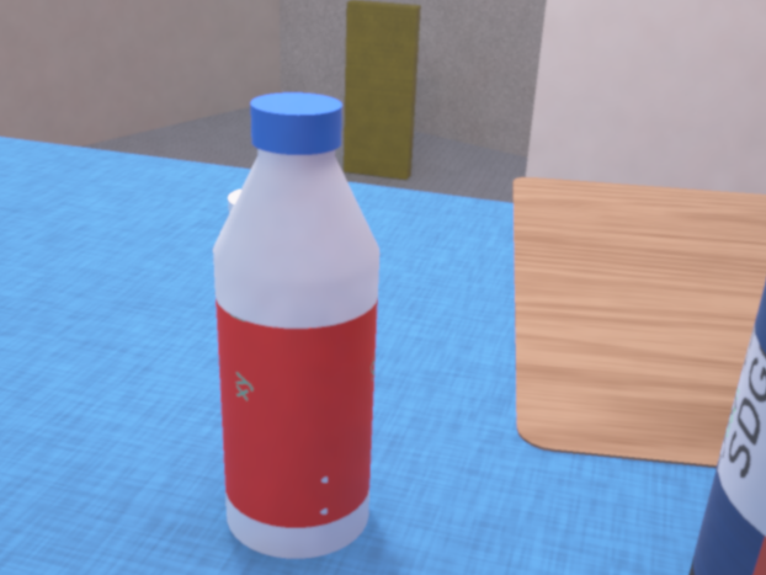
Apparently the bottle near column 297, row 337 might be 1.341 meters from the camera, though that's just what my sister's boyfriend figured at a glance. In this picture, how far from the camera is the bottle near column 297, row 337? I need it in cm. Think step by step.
Actual size ~ 17.3 cm
Edges: (296, 94), (296, 558)
Apparent size = 558 - 94 = 464 px
Focal length ~ 920 px
Depth = focal length * actual size / apparent size = 920 * 17.3 / 464 = 34.3 cm
